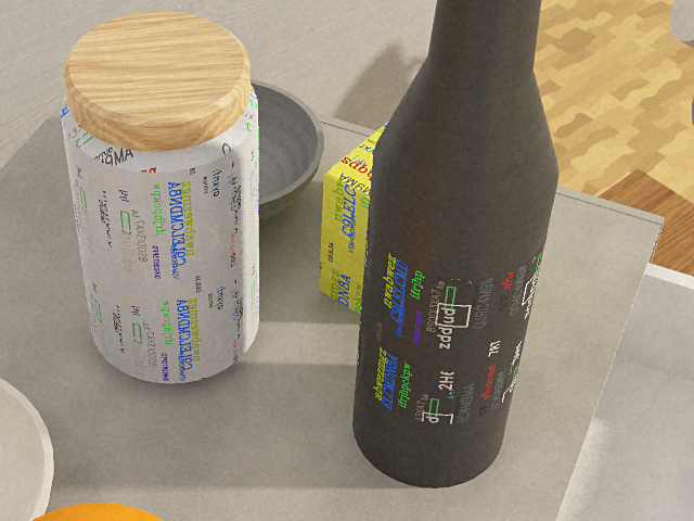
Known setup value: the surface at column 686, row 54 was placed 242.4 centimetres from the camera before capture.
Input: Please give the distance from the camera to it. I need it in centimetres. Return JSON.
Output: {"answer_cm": 242.4}
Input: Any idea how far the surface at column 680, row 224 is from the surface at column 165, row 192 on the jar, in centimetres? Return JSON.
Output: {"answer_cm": 70}
